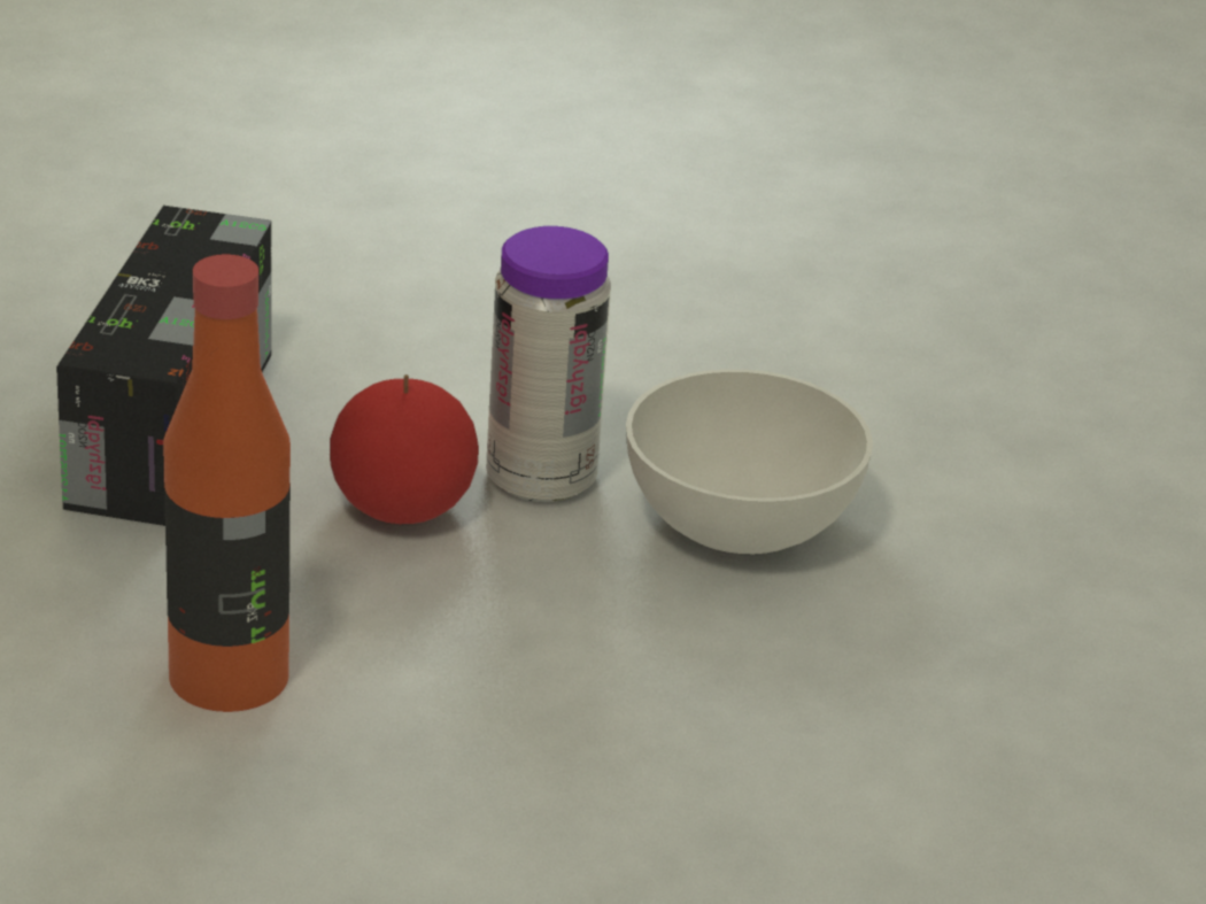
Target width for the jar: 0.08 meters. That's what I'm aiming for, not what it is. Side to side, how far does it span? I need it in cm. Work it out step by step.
Depth: about 156.7 cm
Edge pixels: (492, 360), (605, 367)
Apparent span = sqrt((605 - 492)^2 + (367 - 360)^2) = 113 px
Focal length: about 2950 px
True span = depth * apparent span / focal length = 156.7 * 113 / 2950 = 6.0 cm
